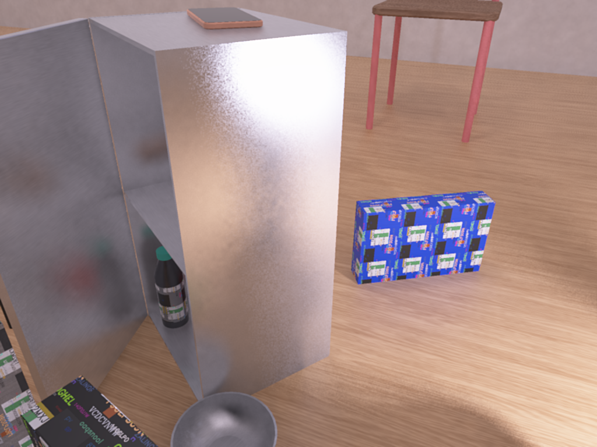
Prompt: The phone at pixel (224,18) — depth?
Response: The phone at pixel (224,18) sits about 625 mm away.

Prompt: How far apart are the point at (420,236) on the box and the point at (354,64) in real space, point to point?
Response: Approximately 2222 mm.

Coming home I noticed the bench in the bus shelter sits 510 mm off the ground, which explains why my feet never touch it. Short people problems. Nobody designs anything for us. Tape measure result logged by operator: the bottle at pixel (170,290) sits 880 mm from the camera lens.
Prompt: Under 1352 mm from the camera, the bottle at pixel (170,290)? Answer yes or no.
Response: Yes.

